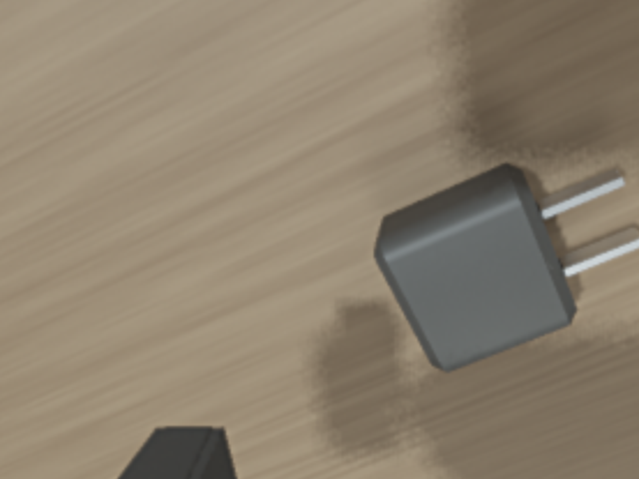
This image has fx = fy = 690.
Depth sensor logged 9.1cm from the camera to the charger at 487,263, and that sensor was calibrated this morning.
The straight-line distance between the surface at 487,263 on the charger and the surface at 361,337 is 3.1cm.
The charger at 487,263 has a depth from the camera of 9.1cm.
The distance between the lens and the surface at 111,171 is 11.1cm.
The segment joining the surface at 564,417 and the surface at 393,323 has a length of 3.5cm.
